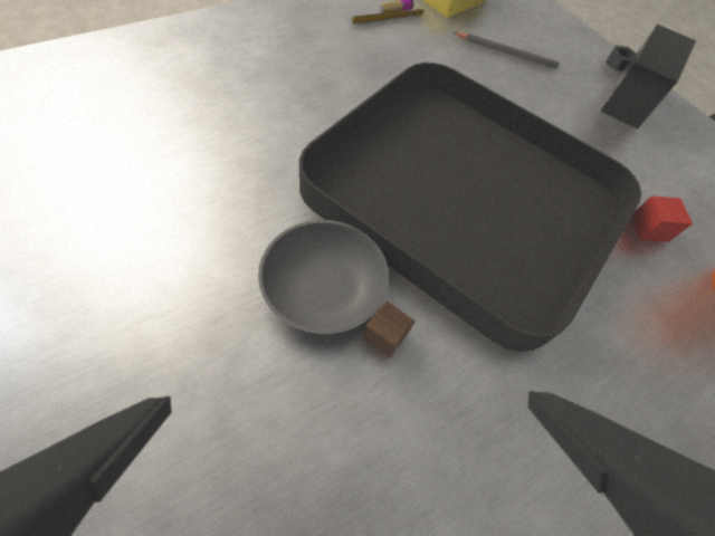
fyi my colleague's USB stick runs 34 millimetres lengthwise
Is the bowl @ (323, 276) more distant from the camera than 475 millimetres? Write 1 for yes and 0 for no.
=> 0
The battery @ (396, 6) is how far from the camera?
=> 600 millimetres
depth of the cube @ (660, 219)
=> 422 millimetres
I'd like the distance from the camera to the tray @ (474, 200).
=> 447 millimetres
